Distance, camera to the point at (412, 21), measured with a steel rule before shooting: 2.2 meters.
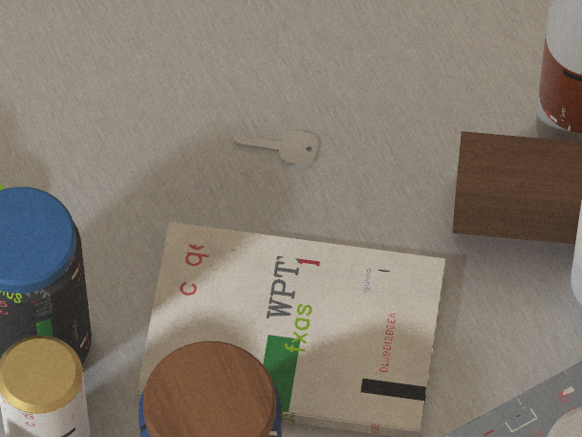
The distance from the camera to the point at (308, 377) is 2.08 meters.
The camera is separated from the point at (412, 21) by 2.2 meters.
